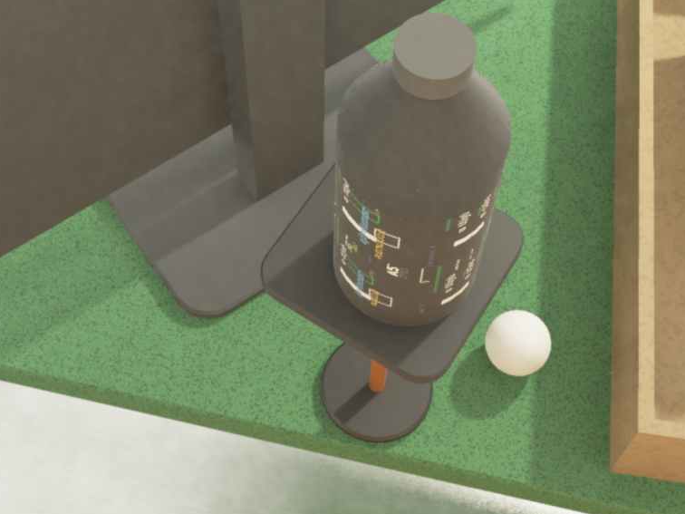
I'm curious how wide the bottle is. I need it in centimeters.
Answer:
6.7 cm
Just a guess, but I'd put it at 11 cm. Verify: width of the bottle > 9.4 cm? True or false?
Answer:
false
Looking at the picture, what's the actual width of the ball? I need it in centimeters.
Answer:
3.9 cm
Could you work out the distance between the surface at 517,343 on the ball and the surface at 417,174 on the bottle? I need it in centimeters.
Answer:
30.1 cm
